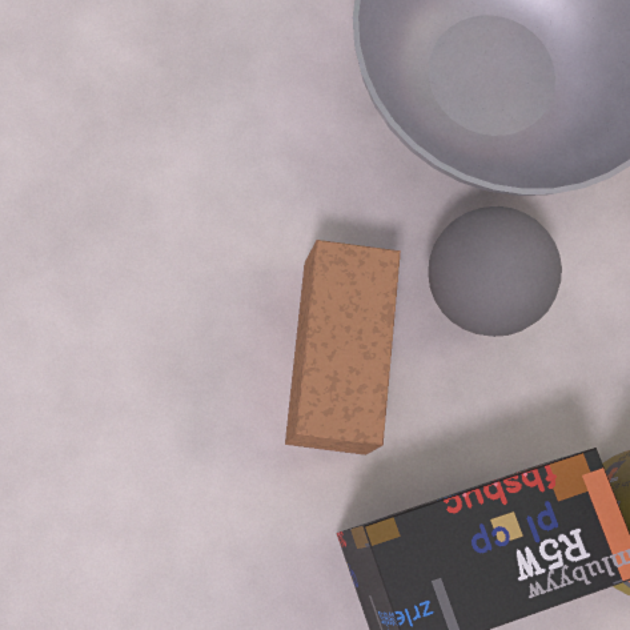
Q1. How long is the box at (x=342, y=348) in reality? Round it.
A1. 10 cm

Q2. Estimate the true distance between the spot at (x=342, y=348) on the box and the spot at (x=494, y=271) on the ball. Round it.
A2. 8 cm

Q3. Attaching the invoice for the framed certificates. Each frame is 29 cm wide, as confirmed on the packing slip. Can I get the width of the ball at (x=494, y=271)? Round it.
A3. 6 cm

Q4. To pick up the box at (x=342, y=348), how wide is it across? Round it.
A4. 5 cm

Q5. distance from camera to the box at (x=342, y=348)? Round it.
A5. 61 cm

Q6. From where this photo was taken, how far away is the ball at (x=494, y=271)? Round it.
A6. 60 cm

